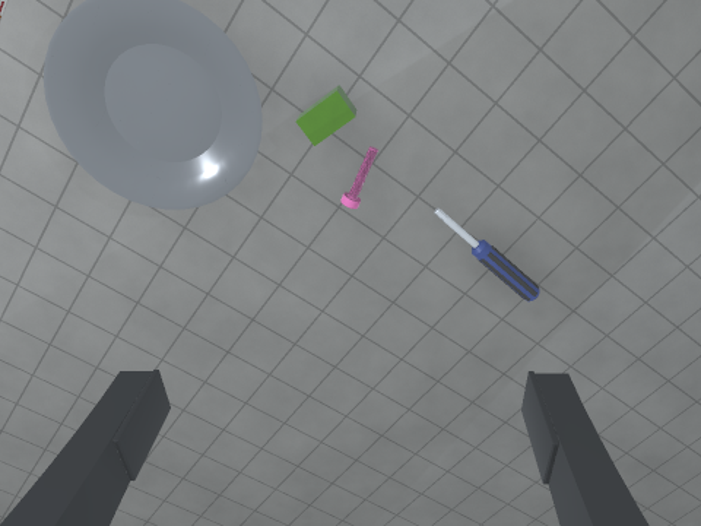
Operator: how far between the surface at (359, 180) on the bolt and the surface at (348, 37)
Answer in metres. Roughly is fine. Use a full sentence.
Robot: A string stretched from the surface at (359, 180) on the bolt to the surface at (348, 37) would measure 0.1m.
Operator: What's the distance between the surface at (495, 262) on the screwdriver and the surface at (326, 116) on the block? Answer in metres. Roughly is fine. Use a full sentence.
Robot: Between the surface at (495, 262) on the screwdriver and the surface at (326, 116) on the block, the distance is 0.18m.
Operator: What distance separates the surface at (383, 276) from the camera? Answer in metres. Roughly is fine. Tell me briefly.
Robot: The depth of the surface at (383, 276) is 0.45m.
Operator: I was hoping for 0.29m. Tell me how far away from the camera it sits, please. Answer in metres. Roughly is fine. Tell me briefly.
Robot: The scene depth at the surface at (383, 276) is 0.45m.
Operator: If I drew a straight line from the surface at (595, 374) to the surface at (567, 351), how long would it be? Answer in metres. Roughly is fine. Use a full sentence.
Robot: Going straight from the surface at (595, 374) to the surface at (567, 351) covers 0.04m.
